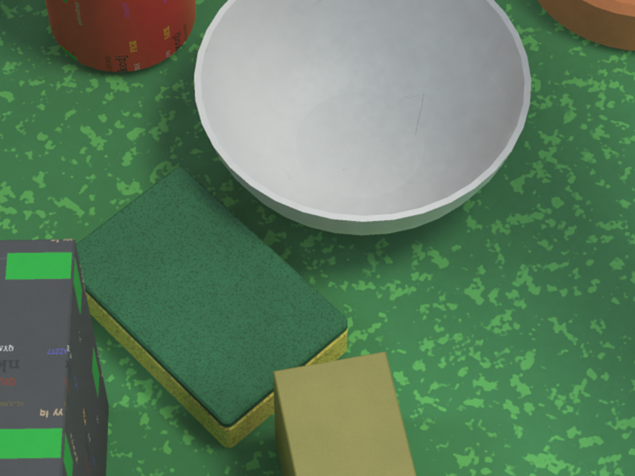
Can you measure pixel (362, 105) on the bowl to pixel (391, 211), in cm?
The vector from pixel (362, 105) on the bowl to pixel (391, 211) has a length of 6.4 cm.
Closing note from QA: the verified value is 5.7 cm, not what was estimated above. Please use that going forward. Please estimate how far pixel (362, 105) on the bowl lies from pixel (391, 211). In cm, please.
The vector from pixel (362, 105) on the bowl to pixel (391, 211) has a length of 5.7 cm.
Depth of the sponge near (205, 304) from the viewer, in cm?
The z-distance from the camera to the sponge near (205, 304) is 75.9 cm.
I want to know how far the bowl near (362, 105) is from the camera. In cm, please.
Measured from the camera, the bowl near (362, 105) is 83.4 cm away.
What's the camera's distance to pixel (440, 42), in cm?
Pixel (440, 42) is at a depth of 82.9 cm.
